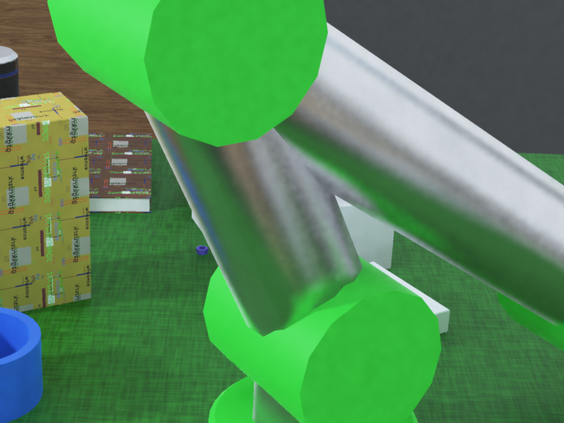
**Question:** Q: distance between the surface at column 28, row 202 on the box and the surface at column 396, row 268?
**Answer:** 0.342 m

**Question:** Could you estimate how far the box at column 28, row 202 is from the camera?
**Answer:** 1.018 m

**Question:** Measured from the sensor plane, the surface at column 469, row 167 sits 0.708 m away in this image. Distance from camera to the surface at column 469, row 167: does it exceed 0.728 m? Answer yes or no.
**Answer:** no

